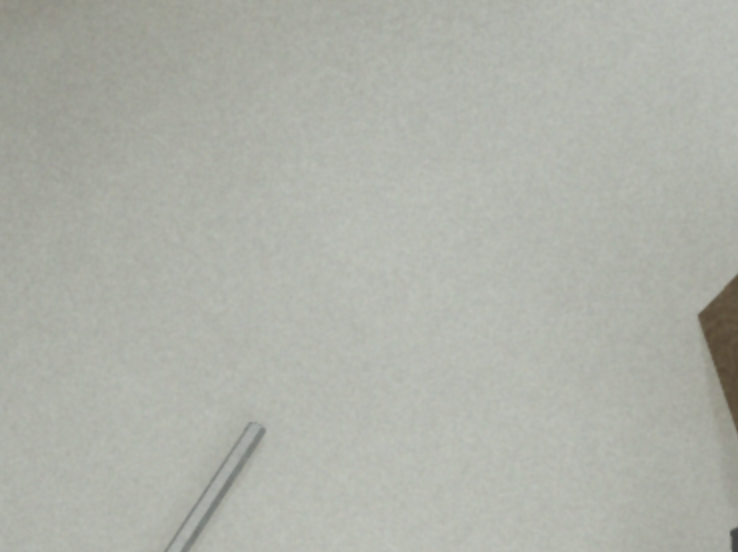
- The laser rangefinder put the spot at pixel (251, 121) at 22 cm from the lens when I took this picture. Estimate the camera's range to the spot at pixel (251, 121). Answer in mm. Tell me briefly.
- The spot at pixel (251, 121) is at a depth of 220 millimetres.
